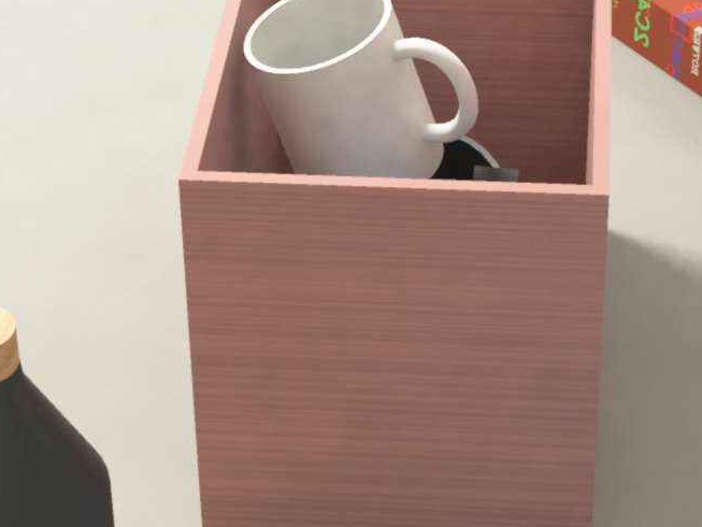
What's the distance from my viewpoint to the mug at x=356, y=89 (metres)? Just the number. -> 1.26
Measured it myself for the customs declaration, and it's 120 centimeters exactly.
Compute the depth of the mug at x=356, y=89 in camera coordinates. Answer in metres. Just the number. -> 1.2
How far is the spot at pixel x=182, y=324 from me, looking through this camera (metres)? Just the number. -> 1.37
